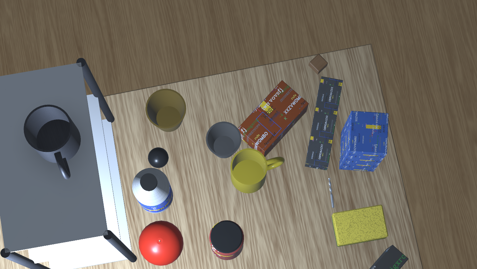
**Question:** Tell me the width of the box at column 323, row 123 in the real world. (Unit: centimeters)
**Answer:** 4 centimeters

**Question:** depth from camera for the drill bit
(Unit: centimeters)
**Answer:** 221 centimeters

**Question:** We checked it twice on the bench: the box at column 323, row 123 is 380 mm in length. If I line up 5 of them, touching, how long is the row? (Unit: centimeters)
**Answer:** 190 centimeters

